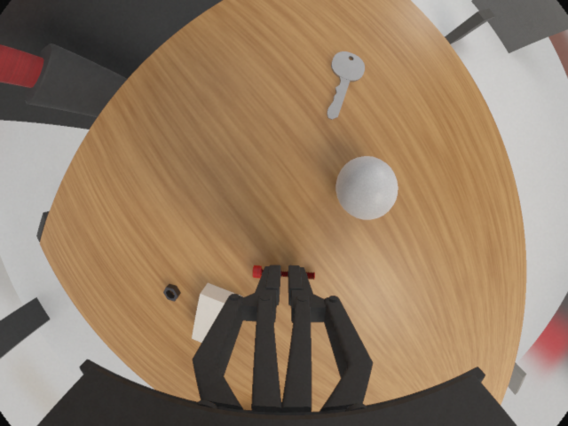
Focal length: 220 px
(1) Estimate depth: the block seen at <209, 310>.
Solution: 5.7 inches
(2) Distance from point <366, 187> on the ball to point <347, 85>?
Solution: 3.1 inches
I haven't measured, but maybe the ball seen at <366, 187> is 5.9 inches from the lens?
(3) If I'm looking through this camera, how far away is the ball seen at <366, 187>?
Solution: 4.1 inches
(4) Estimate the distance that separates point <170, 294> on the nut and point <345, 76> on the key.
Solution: 8.6 inches
